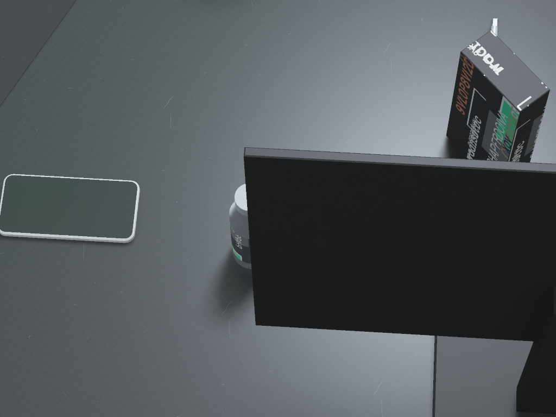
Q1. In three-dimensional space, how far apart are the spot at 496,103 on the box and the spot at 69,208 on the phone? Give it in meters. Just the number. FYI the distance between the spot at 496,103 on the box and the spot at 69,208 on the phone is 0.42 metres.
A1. 0.42

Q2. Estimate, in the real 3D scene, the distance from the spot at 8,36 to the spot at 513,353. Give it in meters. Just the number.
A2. 1.26

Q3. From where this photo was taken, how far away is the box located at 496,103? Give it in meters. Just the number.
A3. 1.48

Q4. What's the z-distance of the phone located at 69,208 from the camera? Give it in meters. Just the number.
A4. 1.59

